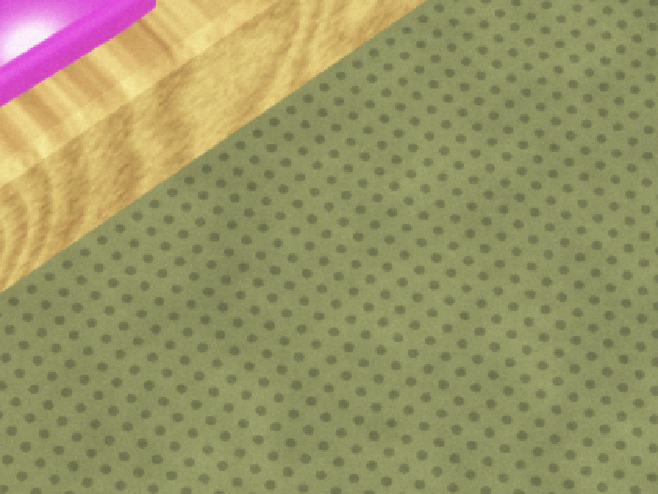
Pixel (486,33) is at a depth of 143.2 centimetres.
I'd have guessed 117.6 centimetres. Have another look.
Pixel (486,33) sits 143.2 centimetres from the camera.
